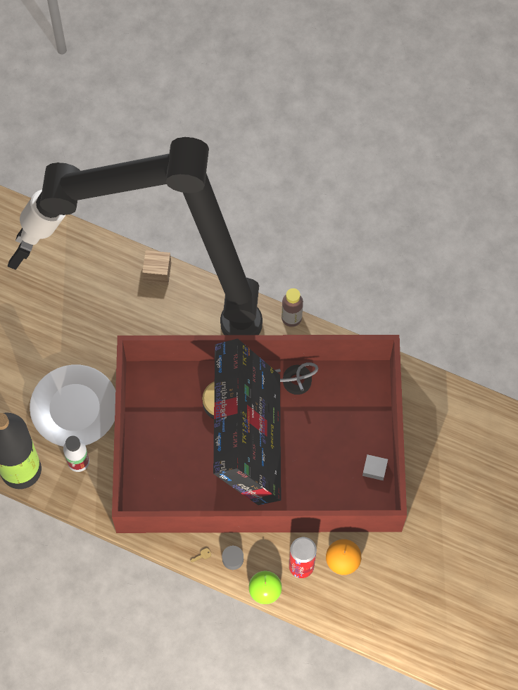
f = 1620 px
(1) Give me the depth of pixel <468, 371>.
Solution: I'd say 14.5 ft.
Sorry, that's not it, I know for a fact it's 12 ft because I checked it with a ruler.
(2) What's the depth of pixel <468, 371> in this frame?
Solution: The camera is 12 ft from pixel <468, 371>.
